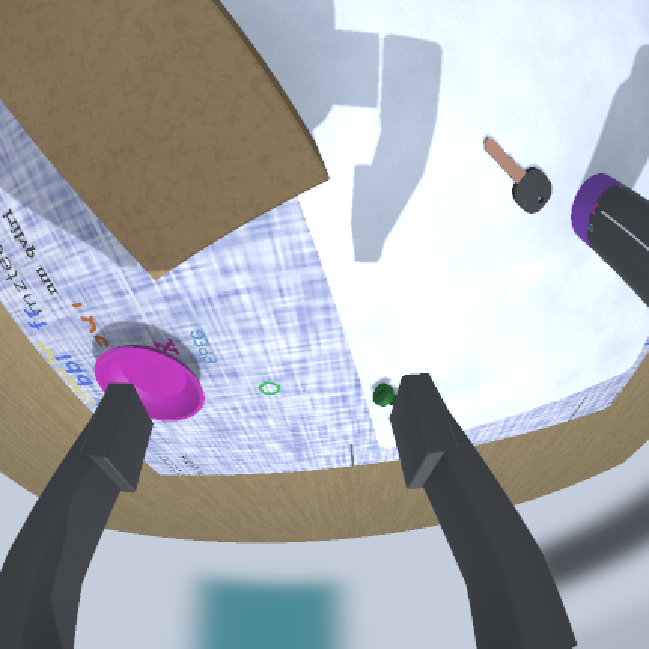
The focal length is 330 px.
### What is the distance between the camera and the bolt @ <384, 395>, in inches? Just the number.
8.4

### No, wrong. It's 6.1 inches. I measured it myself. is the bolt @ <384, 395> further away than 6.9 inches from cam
Nope.

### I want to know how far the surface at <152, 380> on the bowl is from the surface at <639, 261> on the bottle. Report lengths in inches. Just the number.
8.2

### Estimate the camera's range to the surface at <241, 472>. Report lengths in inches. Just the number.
9

